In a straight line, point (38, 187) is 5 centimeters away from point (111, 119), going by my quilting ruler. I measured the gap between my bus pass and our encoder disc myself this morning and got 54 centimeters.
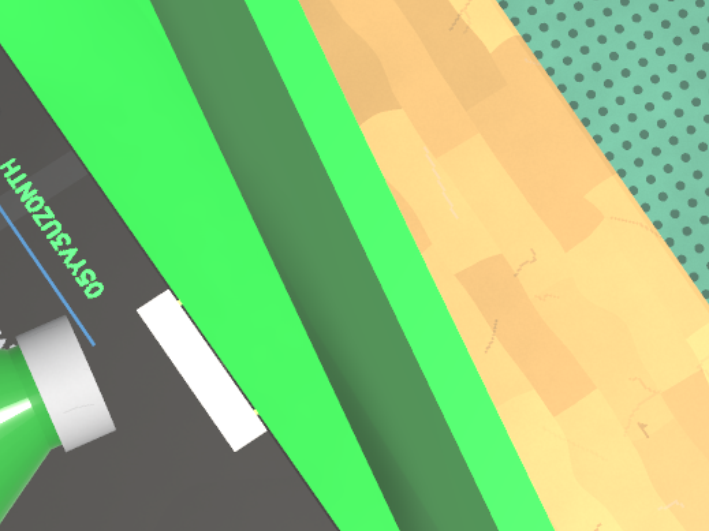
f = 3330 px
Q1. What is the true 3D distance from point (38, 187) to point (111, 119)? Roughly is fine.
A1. 5 centimeters

